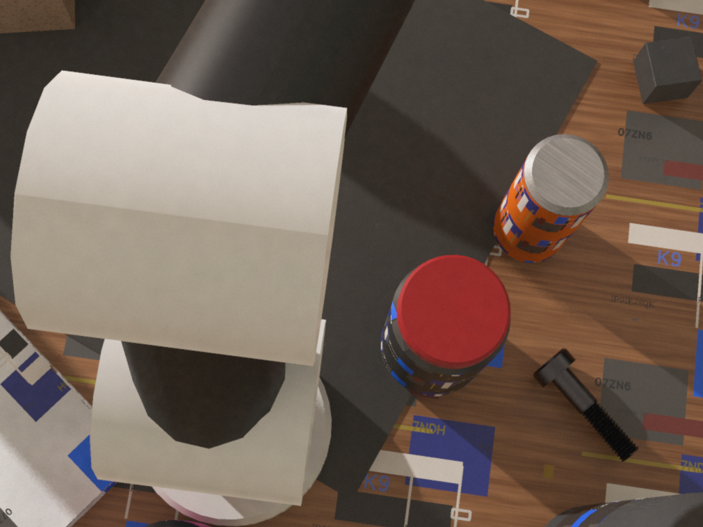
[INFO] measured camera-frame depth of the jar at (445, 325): 69 cm.
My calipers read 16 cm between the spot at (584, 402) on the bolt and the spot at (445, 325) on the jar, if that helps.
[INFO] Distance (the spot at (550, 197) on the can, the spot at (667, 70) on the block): 20 cm.
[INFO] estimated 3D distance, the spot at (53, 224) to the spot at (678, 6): 63 cm.
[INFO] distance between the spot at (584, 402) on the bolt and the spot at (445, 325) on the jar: 16 cm.
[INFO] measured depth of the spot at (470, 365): 69 cm.
